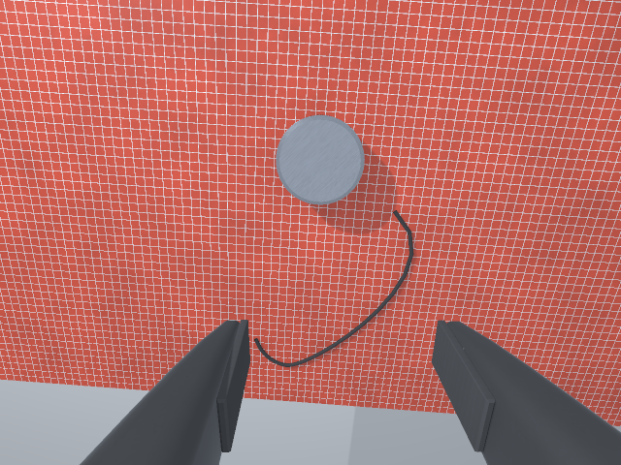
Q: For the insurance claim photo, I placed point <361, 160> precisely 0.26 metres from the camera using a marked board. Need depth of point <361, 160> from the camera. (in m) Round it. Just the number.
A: 0.26
